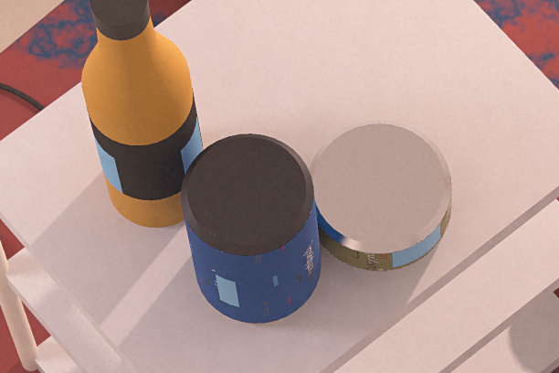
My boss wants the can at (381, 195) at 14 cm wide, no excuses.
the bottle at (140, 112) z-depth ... 170 cm
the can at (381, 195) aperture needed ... 8 cm
